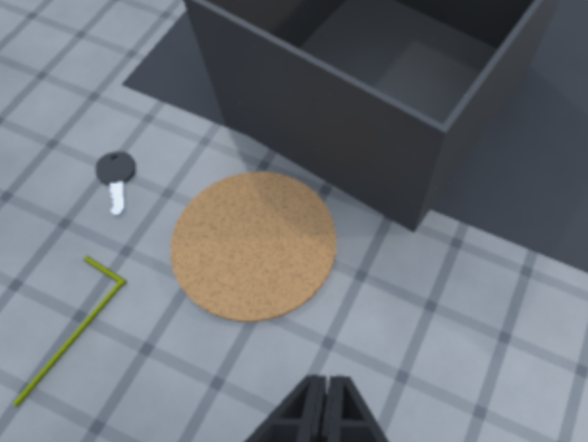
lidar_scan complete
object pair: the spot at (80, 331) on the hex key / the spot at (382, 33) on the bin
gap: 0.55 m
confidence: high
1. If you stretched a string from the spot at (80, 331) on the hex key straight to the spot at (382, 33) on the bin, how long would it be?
0.55 m
